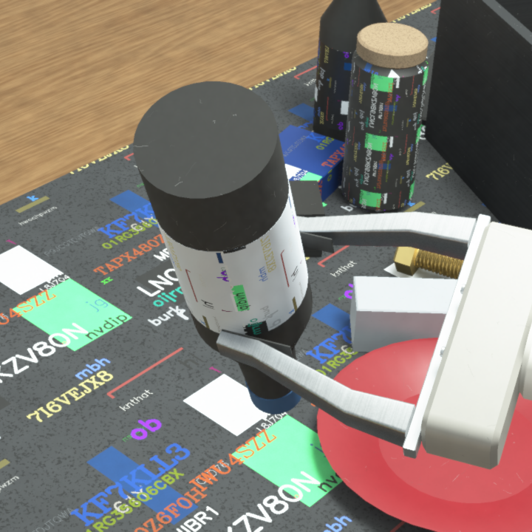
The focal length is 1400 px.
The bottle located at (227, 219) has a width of 5.8 centimeters.
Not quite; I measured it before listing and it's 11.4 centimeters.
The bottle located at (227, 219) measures 11.4 centimeters across.
